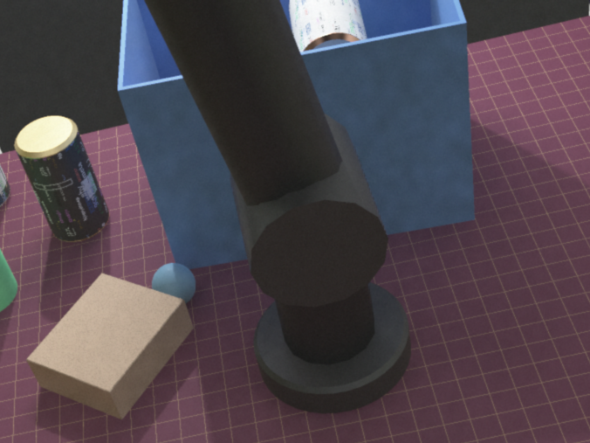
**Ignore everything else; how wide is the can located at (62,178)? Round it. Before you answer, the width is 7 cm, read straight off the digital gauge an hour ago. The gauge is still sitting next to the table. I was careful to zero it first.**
7 cm

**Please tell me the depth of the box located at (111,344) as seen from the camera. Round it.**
around 104 cm

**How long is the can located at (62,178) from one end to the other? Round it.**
around 14 cm

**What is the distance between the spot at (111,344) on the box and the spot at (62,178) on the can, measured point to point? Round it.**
around 23 cm

